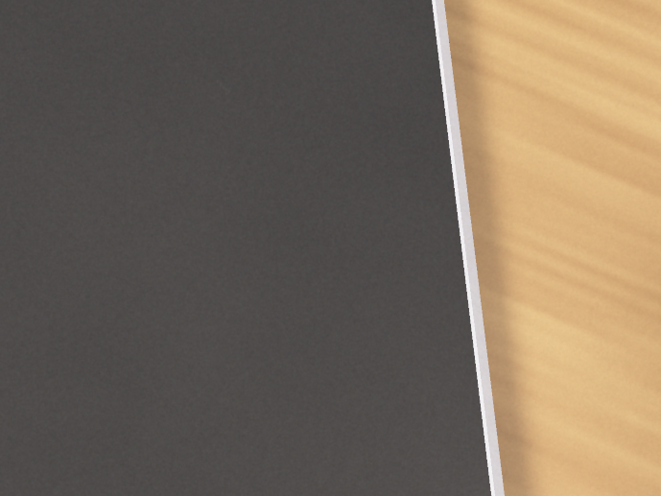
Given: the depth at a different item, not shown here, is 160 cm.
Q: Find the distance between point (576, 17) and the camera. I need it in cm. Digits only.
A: 52.2
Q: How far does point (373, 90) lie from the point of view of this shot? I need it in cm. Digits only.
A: 50.6
